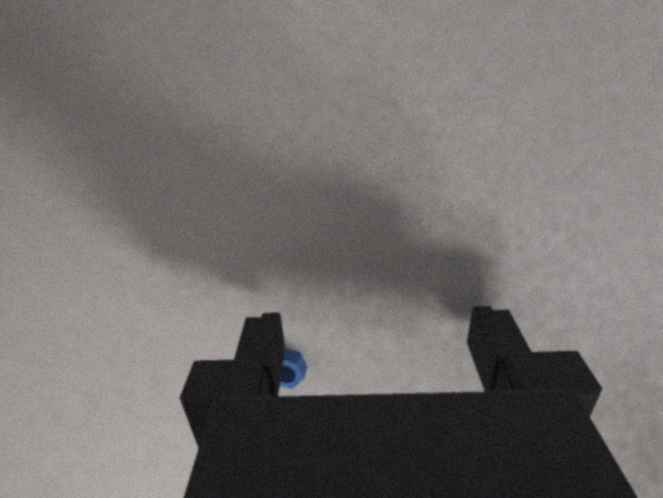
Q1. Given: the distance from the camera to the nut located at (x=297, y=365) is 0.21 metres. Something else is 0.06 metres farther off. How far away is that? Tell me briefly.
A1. Going by the figure you gave, it's 0.27 metres.

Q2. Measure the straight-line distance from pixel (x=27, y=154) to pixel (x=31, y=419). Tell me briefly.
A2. 0.19 metres

